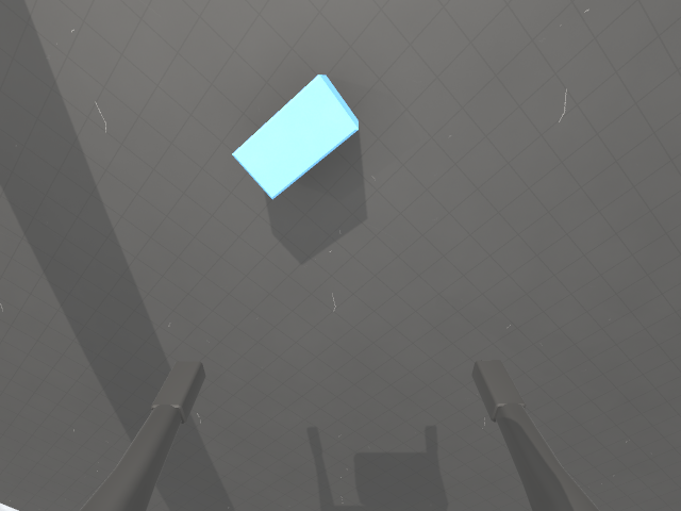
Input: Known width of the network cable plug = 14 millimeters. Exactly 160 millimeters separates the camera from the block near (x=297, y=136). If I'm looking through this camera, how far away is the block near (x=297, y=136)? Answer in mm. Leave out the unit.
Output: 160
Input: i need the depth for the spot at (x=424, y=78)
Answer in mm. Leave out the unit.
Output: 184
